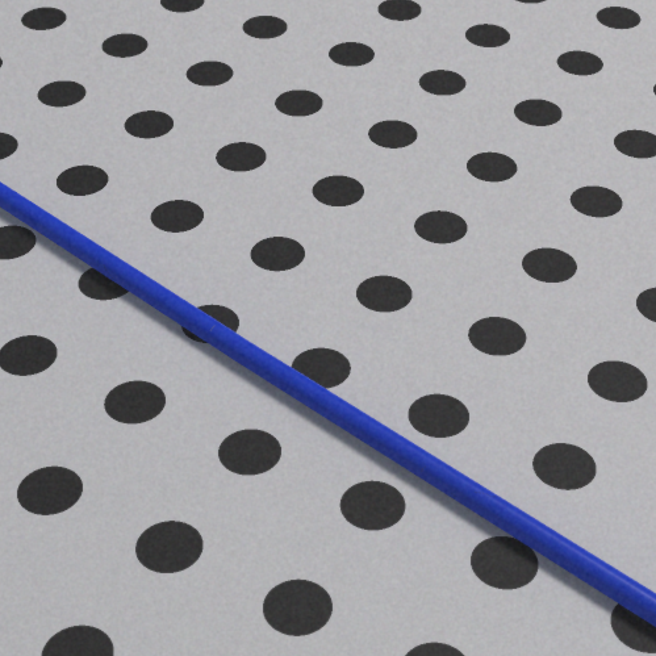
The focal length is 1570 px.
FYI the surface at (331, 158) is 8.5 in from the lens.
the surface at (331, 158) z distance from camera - 8.5 in.
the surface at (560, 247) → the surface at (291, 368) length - 1.7 in.
